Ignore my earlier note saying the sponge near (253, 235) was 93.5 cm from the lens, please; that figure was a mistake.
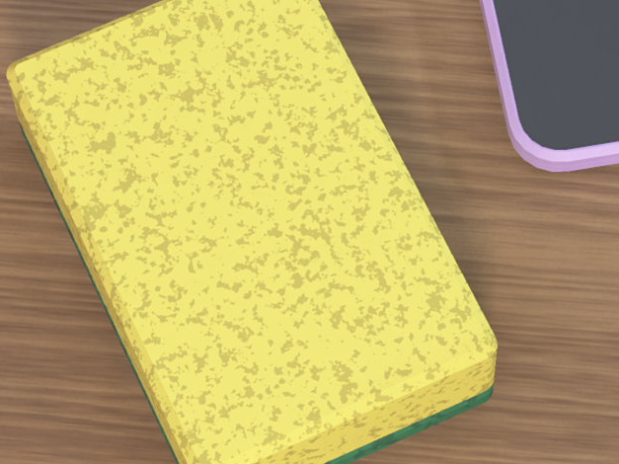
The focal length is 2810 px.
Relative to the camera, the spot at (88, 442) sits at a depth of 57.4 cm.
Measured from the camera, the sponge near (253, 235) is 56.1 cm away.
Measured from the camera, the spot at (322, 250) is 55.9 cm away.
